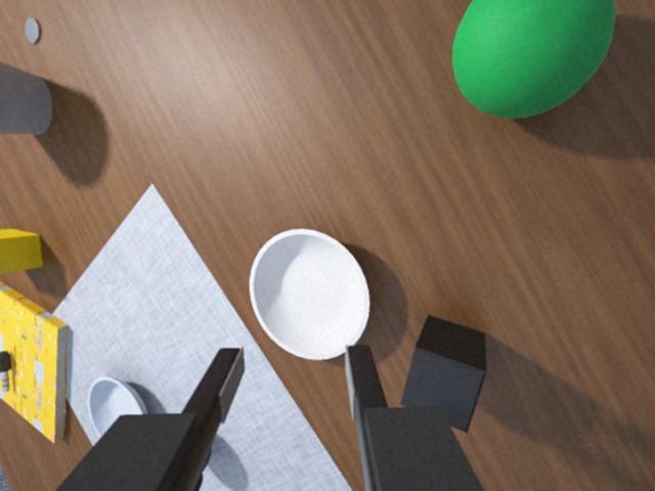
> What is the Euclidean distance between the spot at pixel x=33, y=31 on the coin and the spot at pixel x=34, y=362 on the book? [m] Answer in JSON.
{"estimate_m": 0.34}
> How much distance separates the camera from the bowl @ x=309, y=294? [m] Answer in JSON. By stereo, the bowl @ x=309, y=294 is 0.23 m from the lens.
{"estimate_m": 0.23}
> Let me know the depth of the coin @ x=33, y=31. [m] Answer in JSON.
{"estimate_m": 0.31}
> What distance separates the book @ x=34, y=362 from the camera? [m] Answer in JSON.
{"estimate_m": 0.38}
